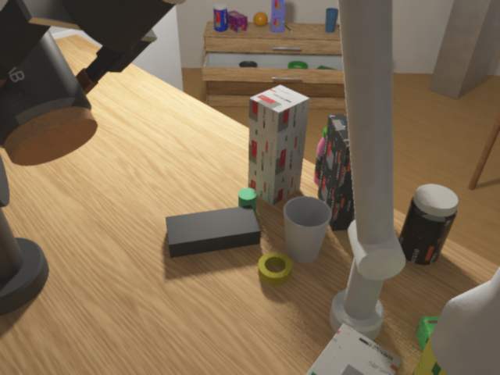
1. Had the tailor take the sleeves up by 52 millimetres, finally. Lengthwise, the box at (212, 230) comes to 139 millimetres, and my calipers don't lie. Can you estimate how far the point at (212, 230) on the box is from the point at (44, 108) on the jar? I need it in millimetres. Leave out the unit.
375
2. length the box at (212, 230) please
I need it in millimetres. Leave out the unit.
139
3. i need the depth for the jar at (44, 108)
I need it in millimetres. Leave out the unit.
329
